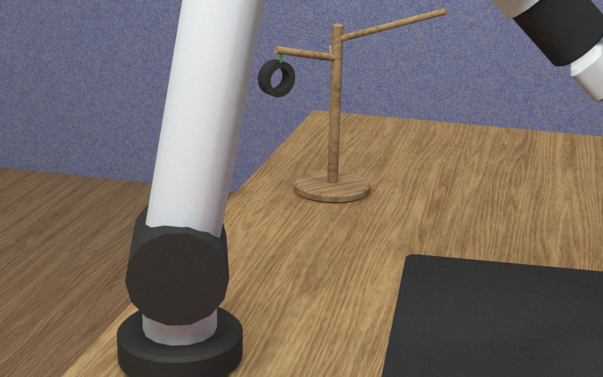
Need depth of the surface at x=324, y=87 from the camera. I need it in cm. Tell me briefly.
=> Close to 392.3 cm.
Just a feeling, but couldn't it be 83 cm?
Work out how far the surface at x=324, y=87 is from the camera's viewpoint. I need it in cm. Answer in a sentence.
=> I'd estimate 392.3 cm.
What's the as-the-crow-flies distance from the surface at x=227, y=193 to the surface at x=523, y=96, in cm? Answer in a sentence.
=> That's roughly 296.7 cm.
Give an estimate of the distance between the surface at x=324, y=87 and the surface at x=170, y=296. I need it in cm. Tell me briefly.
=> About 303.5 cm apart.
